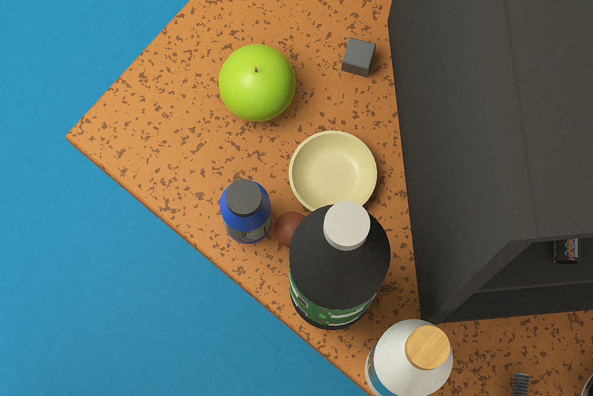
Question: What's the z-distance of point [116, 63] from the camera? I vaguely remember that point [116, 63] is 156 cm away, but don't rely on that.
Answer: 189 cm

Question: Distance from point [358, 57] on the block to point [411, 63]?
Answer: 12 cm

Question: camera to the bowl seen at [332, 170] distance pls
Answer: 105 cm

